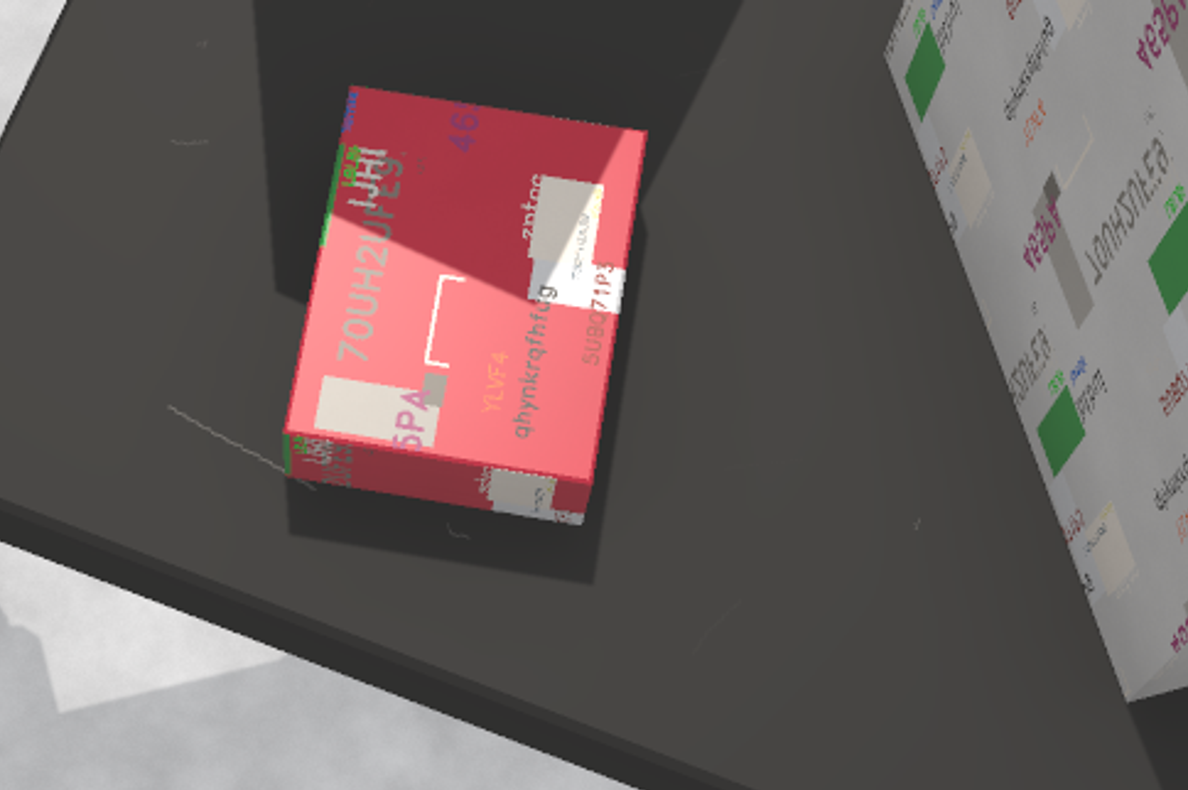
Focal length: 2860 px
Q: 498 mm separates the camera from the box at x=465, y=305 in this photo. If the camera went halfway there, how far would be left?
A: 249 mm.
